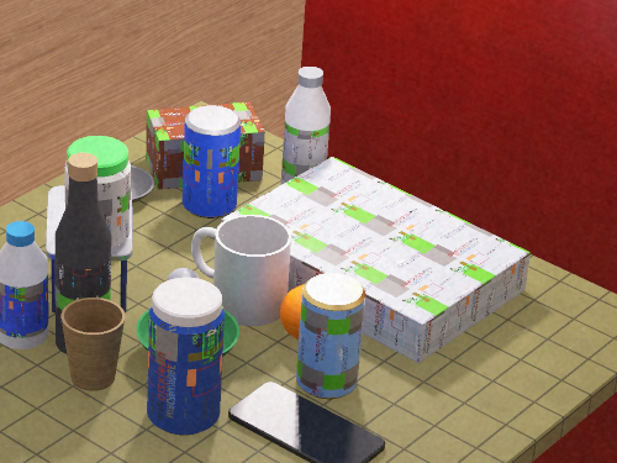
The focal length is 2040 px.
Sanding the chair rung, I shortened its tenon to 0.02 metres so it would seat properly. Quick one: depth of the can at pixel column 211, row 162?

About 2.4 metres.

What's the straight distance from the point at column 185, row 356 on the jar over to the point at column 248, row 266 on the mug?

About 0.21 metres.

